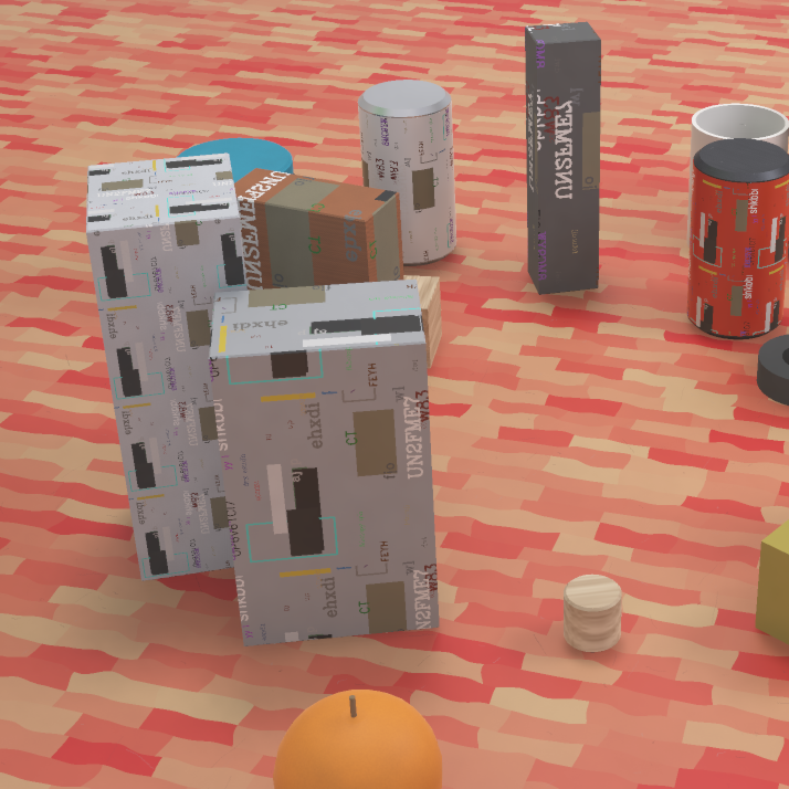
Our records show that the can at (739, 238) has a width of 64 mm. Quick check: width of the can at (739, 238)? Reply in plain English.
64 mm wide.
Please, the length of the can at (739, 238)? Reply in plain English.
133 mm.
